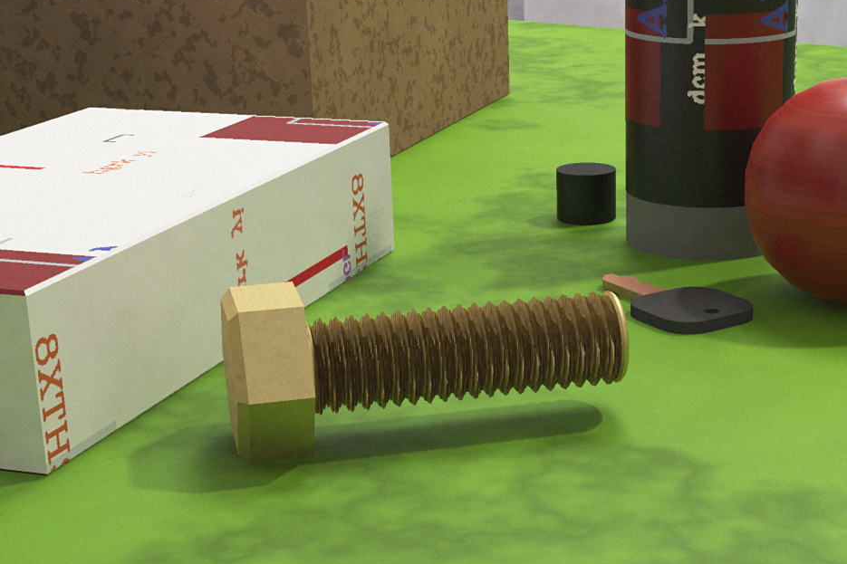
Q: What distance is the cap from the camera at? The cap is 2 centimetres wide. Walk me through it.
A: Physical span ≈ 2.0 cm (your figure)
Opposite edges: (556, 194), (615, 194)
Apparent span = 615 - 556 = 59 px
Focal length ≈ 1700 px
Distance from the camera = focal length · physical span / apparent span = 1700 · 2.0 / 59 = 57.6 cm
